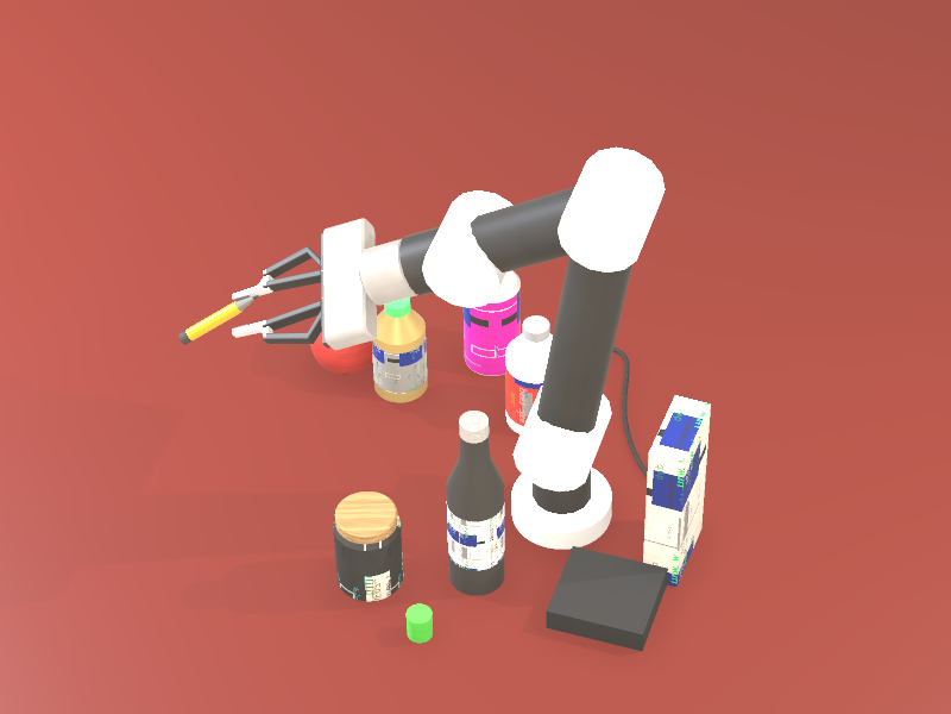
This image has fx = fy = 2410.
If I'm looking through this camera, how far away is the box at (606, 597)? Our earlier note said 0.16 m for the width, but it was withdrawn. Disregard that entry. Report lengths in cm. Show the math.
Real size ≈ 10.8 cm
Edges: (557, 585), (656, 610)
Apparent size = √((656 - 557)² + (610 - 585)²) = 102 px
Distance from the camera = focal length · real size / apparent size = 2410 · 10.8 / 102 = 255.2 cm
